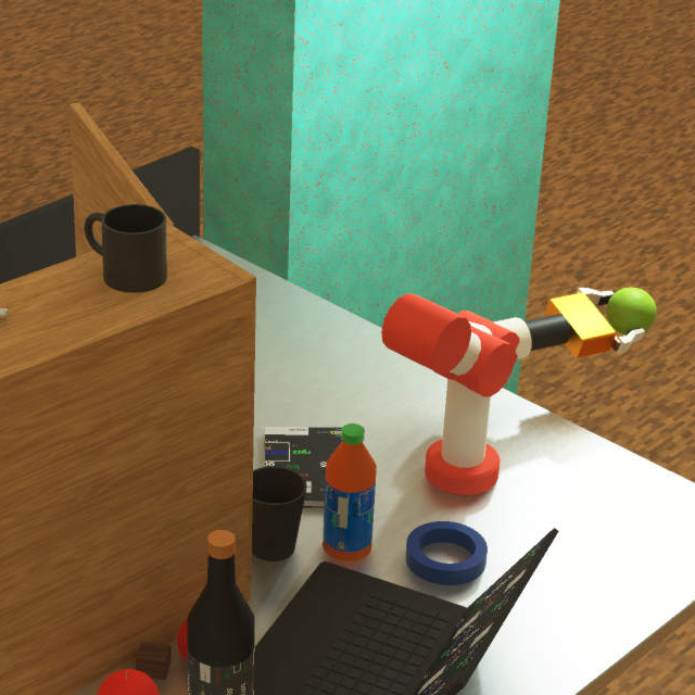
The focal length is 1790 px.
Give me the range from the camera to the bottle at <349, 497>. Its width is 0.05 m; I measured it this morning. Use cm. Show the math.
Actual size = 5.0 cm (your figure)
Edge pixels: (324, 490), (373, 493)
Size in the image = √((373 − 324)² + (493 − 490)²) = 49 px
Depth = focal length × actual size ÷ size in the image = 1790 × 5.0 ÷ 49 = 182.7 cm
